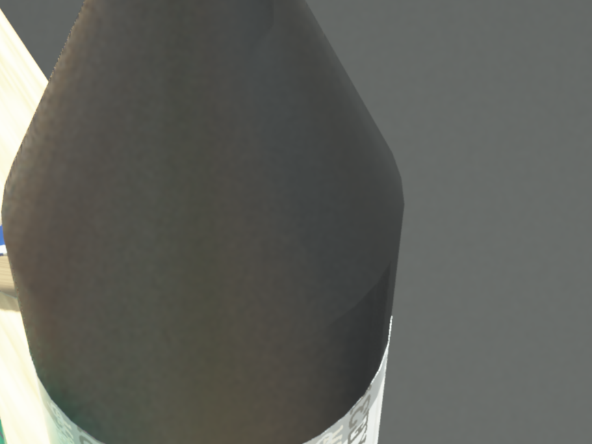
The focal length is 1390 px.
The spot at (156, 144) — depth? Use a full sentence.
The z-distance from the camera to the spot at (156, 144) is 8.7 inches.
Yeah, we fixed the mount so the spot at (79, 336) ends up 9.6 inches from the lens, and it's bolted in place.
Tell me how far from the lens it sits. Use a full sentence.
In camera coordinates, the spot at (79, 336) has a depth of 9.6 inches.
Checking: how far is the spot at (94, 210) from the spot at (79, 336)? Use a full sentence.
Measured in 3D, the distance from the spot at (94, 210) to the spot at (79, 336) is 1 inch.
